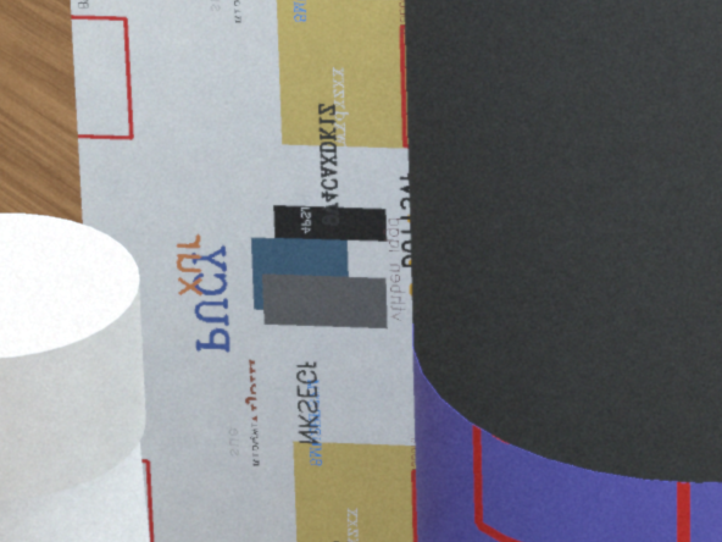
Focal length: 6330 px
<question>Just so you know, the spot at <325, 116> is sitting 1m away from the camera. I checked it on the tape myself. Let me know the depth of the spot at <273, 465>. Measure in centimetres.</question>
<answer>103.3</answer>
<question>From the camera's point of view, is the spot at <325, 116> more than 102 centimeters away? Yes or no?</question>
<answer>no</answer>
